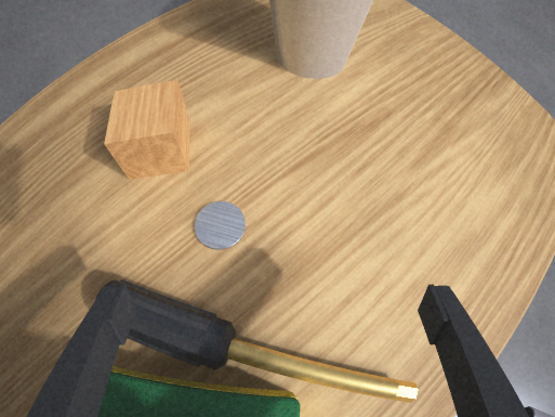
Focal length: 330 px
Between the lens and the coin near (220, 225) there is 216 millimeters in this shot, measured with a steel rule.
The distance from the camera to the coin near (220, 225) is 216 millimeters.
